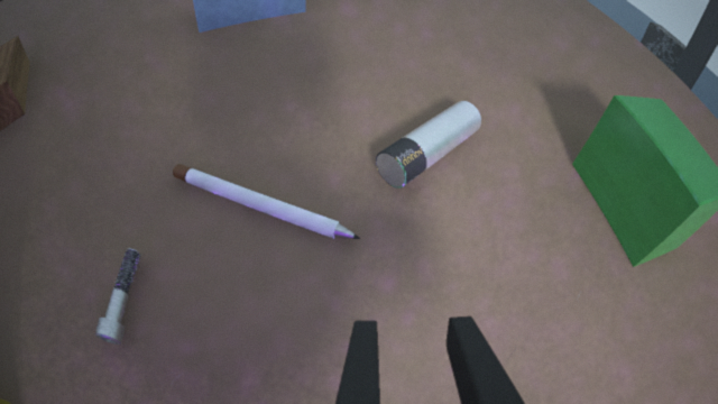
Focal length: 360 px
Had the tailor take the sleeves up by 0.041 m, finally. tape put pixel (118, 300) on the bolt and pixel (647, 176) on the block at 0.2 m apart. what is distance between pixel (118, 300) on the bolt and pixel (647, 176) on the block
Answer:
You said it's 0.2 m.
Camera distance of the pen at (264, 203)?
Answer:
0.128 m from the camera.
